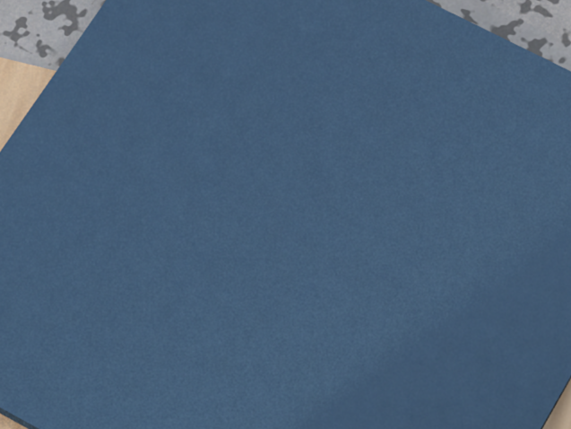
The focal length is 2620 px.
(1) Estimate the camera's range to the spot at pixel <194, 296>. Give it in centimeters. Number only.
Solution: 43.3
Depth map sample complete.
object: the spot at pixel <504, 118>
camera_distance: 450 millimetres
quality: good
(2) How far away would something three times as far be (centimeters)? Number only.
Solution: 135
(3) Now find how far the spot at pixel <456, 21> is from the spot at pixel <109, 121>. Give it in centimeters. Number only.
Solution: 6.3
